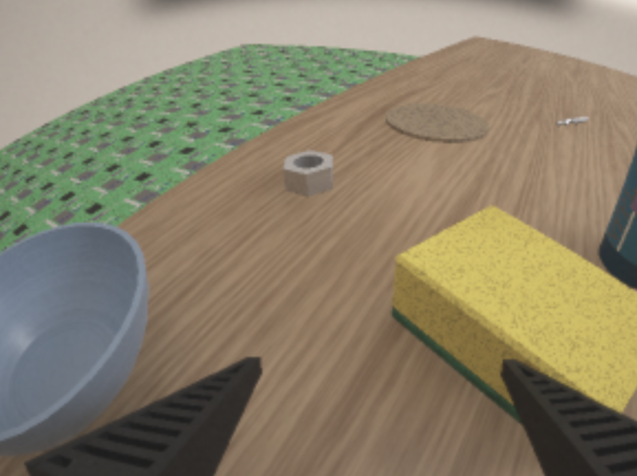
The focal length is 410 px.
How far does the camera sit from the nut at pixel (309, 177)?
Approximately 260 mm
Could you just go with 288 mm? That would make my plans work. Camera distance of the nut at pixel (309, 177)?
Approximately 260 mm
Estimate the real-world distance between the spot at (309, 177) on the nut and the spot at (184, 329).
Approximately 127 mm
